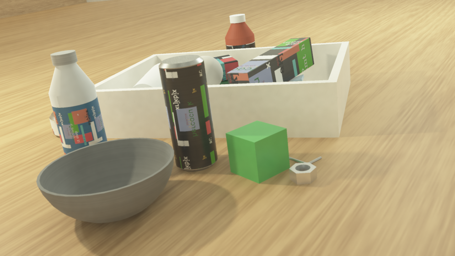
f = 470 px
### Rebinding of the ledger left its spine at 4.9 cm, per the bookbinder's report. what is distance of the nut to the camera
49.6 cm

